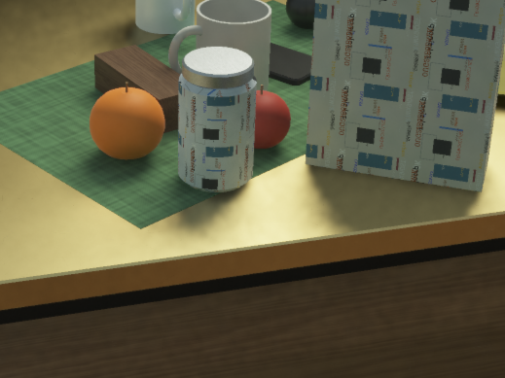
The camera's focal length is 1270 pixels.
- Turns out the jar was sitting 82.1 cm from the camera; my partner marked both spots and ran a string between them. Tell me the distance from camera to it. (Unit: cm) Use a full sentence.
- The jar is at a depth of 82.1 cm.
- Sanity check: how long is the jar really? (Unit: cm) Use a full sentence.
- The true length of the jar, not its pixel size, is 9.7 cm.
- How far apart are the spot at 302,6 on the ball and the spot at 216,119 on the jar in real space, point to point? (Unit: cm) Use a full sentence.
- The segment joining the spot at 302,6 on the ball and the spot at 216,119 on the jar has a length of 29.1 cm.
